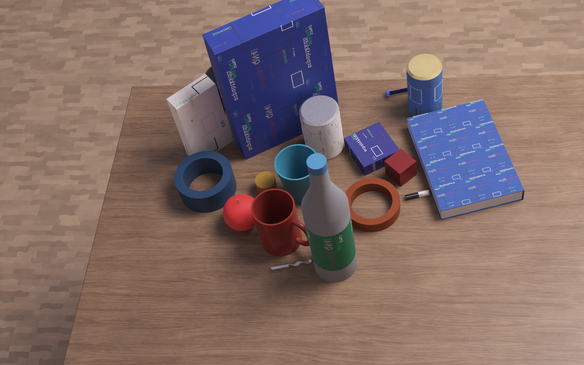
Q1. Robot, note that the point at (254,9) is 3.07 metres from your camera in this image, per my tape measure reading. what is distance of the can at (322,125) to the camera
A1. The camera is 1.61 metres from the can at (322,125).

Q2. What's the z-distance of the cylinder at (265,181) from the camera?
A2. The depth is 1.66 metres.

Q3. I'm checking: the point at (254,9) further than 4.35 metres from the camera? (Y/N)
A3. N

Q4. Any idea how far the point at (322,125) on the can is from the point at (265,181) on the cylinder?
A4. 0.15 metres

